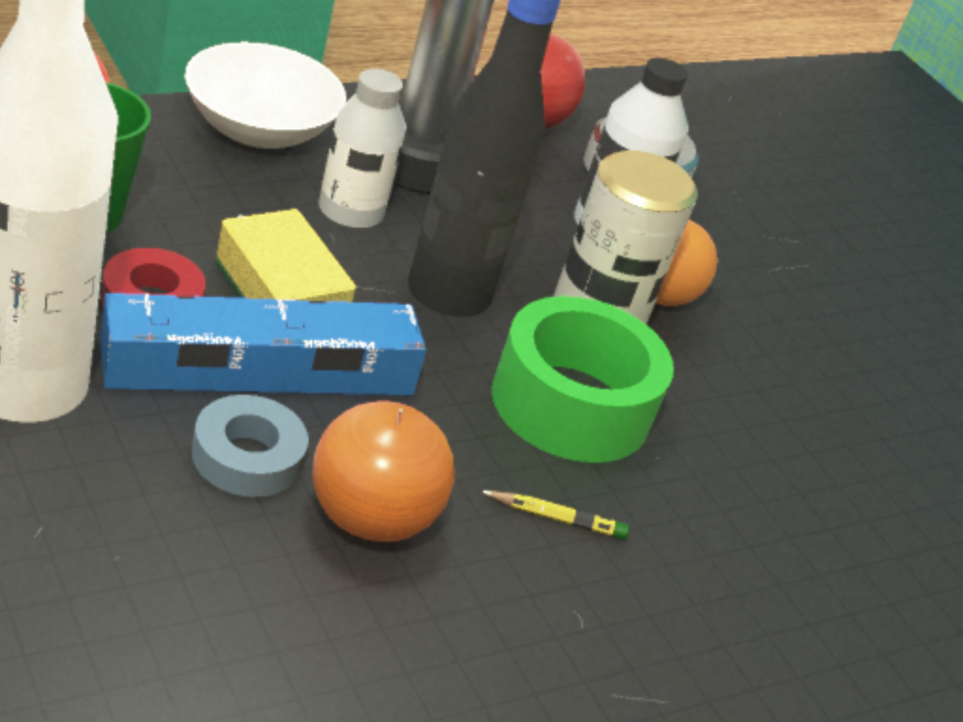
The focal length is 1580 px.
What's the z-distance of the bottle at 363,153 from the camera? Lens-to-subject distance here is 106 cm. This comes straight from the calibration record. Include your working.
Depth ≈ 106.0 cm (given)
Answer: 106.0 cm
